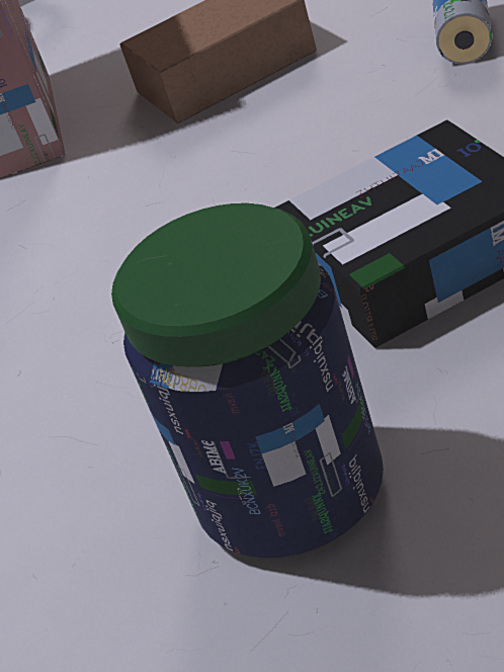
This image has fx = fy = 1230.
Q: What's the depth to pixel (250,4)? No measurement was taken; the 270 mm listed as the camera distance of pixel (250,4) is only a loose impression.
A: approximately 631 mm
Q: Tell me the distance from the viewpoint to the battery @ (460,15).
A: approximately 573 mm
